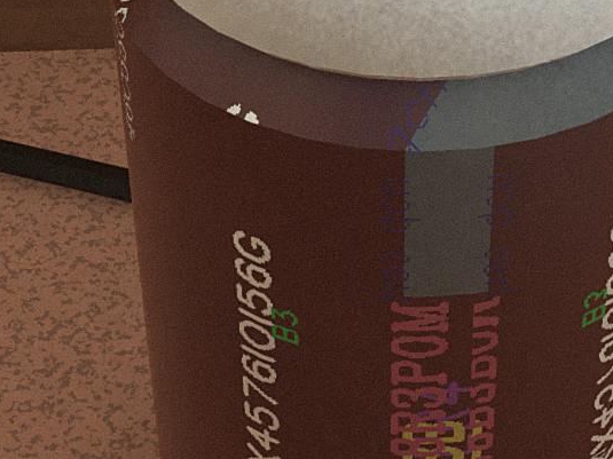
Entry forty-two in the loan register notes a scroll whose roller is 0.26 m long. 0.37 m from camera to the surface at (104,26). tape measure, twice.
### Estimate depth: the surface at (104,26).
0.37 m

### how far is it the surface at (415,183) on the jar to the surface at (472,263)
0.013 m

